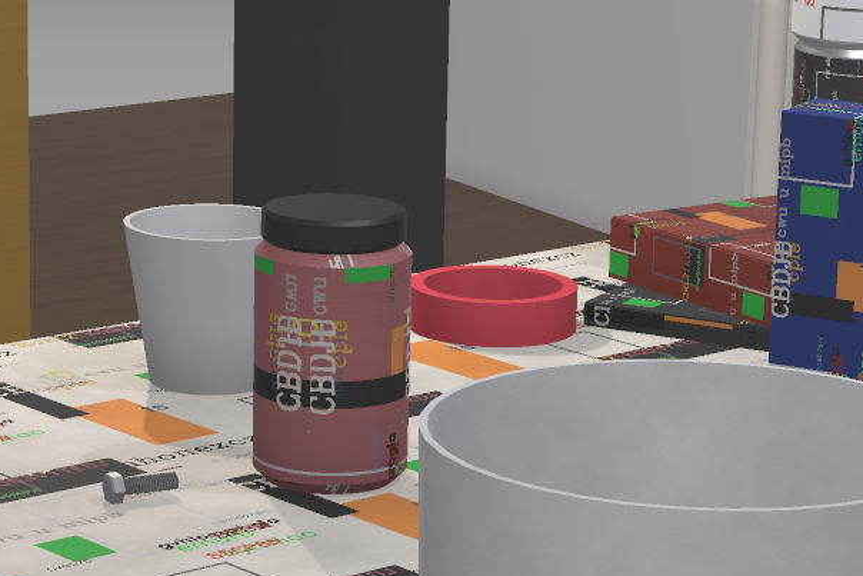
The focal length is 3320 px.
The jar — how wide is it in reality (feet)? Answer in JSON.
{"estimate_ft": 0.2}

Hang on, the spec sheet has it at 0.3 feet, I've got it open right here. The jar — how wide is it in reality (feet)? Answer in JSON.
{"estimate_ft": 0.3}

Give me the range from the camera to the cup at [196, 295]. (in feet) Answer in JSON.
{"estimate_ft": 7.1}

